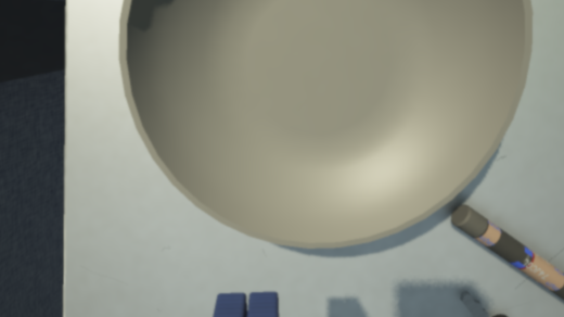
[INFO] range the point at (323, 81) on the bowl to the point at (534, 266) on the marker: 0.157 metres
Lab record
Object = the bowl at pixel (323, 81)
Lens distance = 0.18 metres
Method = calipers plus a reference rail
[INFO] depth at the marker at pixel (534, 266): 0.208 metres
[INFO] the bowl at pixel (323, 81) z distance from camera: 0.18 metres
